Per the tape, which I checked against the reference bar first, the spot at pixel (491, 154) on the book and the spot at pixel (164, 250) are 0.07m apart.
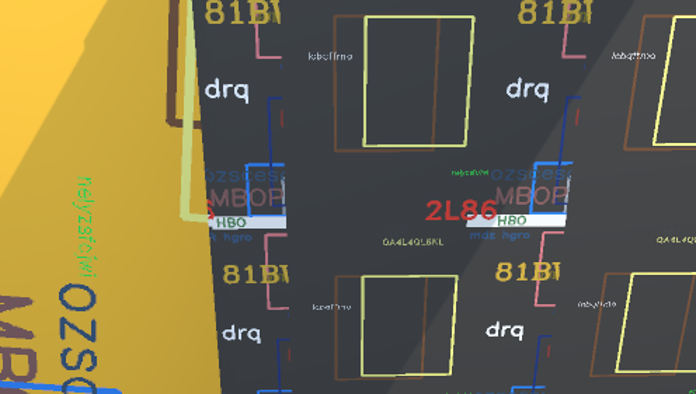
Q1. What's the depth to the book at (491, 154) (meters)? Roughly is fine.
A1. The distance from the camera to the book at (491, 154) is 0.16m.

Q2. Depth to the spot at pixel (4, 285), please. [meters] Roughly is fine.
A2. Seen from the camera, the spot at pixel (4, 285) lies at a depth of 0.2m.

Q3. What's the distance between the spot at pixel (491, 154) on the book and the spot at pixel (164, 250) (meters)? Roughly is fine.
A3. The distance from the spot at pixel (491, 154) on the book to the spot at pixel (164, 250) is 0.07m.

